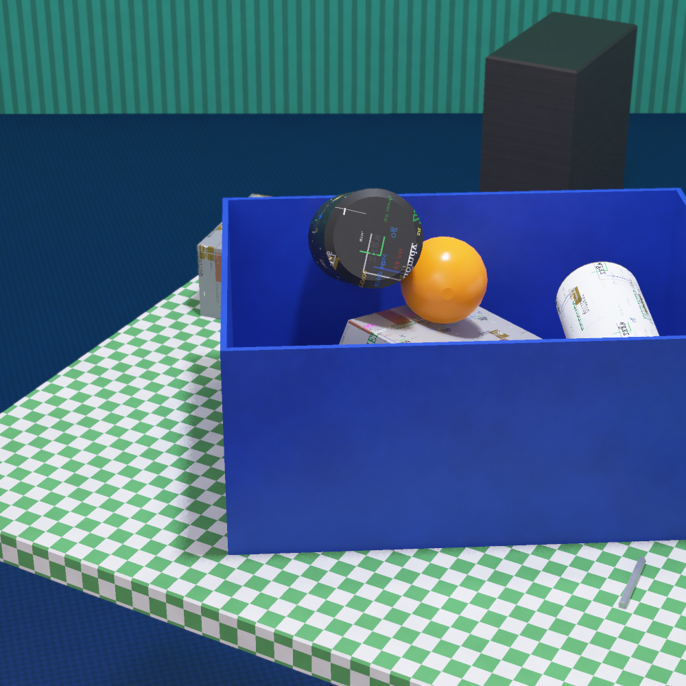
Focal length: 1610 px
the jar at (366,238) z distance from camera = 116.8 centimetres
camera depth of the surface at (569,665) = 106.7 centimetres
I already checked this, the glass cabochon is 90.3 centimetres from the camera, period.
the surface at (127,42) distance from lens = 407 centimetres
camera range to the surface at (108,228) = 353.6 centimetres
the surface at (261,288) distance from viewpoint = 135.8 centimetres
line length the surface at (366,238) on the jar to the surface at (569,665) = 33.4 centimetres
